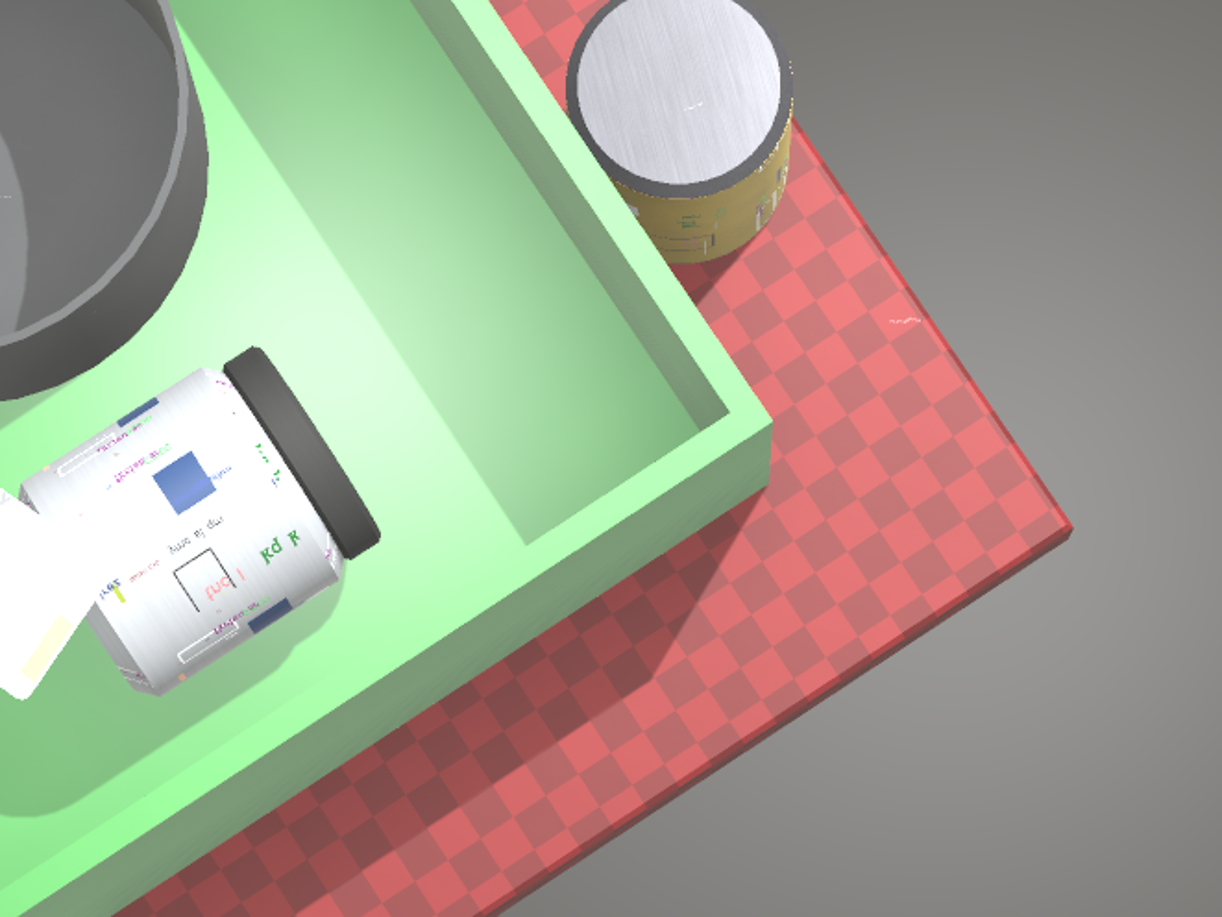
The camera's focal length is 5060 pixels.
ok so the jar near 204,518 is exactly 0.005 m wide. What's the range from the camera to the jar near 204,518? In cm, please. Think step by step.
0.005 m can't be right, so I'll go by the picture.
True size: about 8.1 cm
Endpoints: (112, 575), (323, 439)
Size in pixels = sqrt((323 - 112)^2 + (575 - 439)^2) = 251 px
Distance = focal length * true size / size in pixels = 5060 * 8.1 / 251 = 163.3 cm
